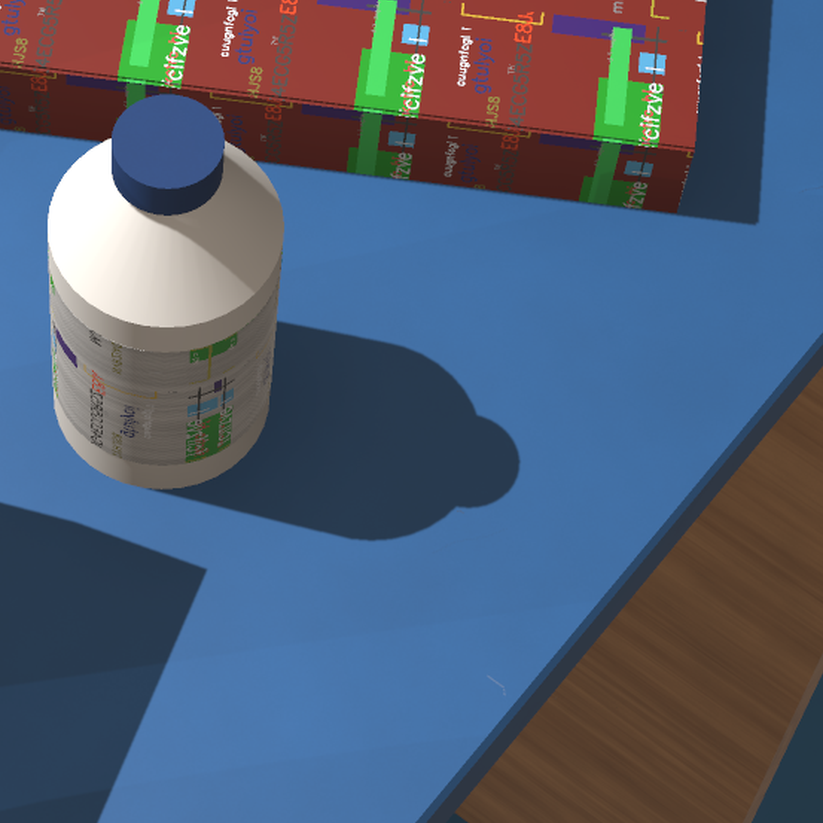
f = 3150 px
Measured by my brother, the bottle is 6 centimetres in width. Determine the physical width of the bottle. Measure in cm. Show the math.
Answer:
Real span ≈ 6.0 cm (your figure)
There's nothing to calculate: the width is 6.0 cm.
